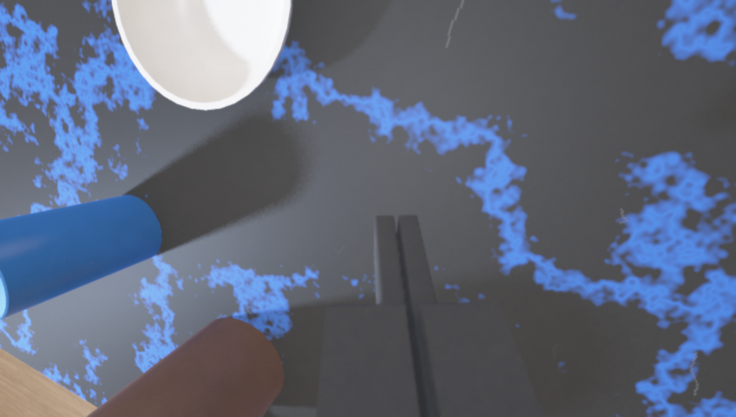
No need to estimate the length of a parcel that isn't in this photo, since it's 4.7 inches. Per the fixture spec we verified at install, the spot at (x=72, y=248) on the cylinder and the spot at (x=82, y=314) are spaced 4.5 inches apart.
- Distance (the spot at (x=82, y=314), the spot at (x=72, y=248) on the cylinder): 4.5 inches.
